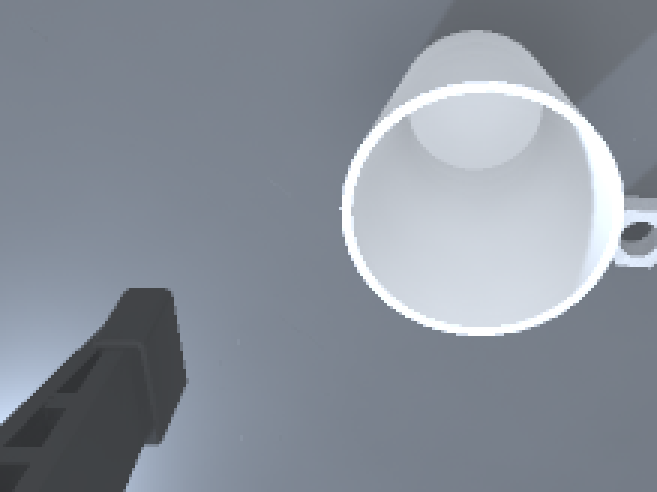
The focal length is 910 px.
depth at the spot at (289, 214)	15.3 inches
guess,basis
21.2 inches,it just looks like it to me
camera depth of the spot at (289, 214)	15.3 inches
